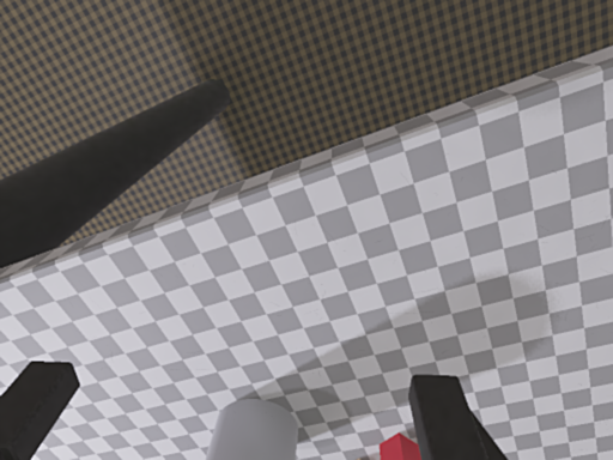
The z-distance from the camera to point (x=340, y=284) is 251 mm.
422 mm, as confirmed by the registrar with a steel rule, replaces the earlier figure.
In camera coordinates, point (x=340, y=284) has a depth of 422 mm.
